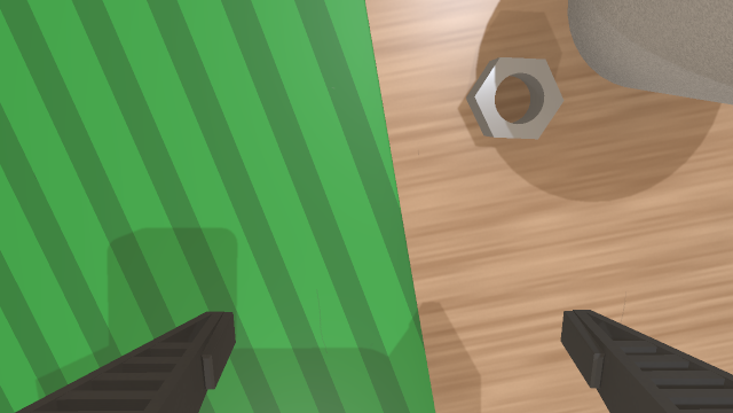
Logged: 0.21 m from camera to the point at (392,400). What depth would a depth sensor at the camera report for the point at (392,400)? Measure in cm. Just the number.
21

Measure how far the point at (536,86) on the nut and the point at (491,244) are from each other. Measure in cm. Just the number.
5.8

